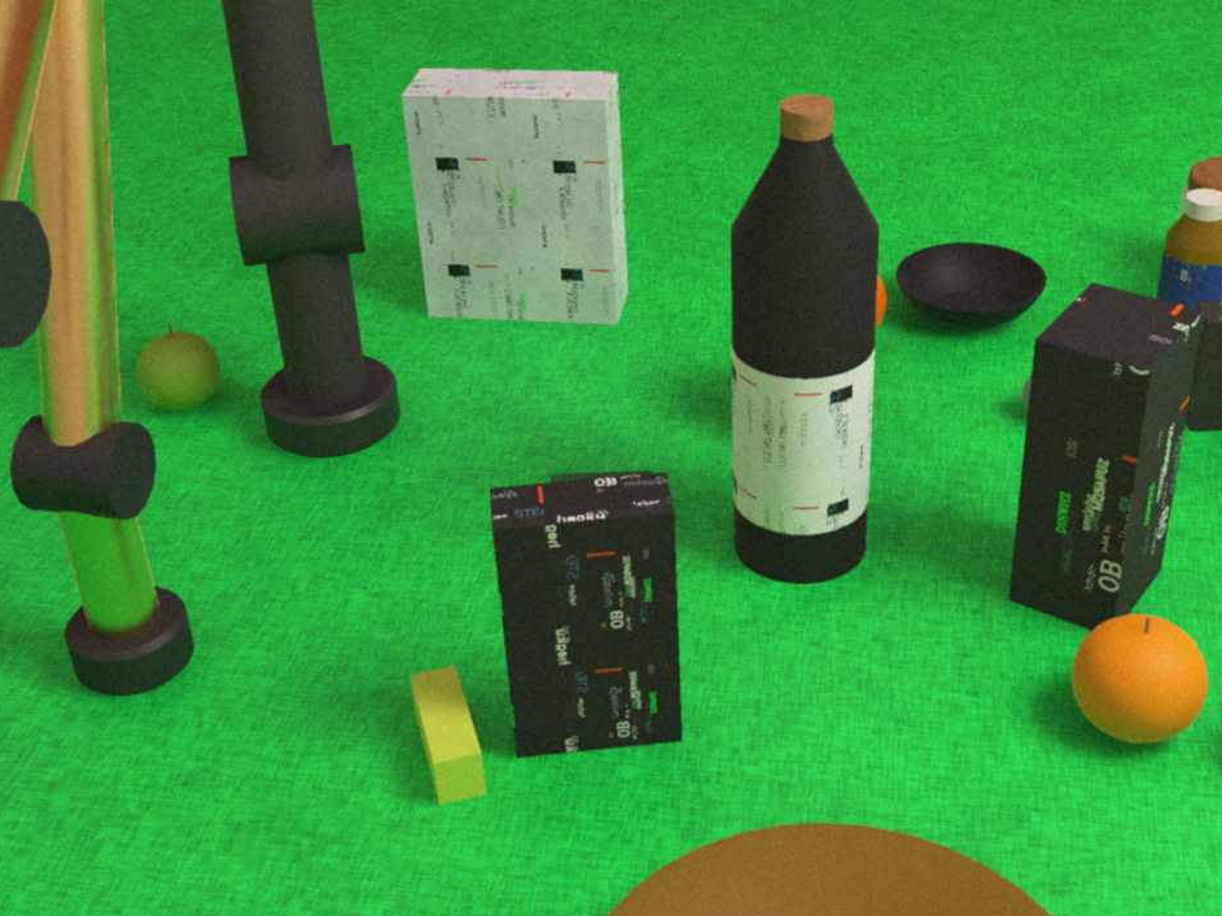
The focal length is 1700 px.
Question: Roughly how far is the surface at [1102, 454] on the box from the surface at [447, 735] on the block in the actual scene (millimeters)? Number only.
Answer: 408

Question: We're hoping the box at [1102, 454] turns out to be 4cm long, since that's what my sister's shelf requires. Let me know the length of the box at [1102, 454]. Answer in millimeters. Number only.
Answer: 208

